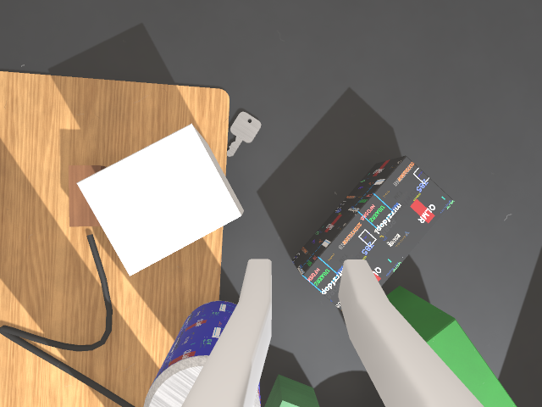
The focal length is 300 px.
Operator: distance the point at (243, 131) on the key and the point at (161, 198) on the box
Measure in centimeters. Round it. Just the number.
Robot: 12
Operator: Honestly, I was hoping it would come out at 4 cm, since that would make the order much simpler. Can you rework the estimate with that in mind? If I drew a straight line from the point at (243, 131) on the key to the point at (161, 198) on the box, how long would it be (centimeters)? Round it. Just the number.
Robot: 12
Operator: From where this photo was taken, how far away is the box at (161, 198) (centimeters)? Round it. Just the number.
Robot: 21
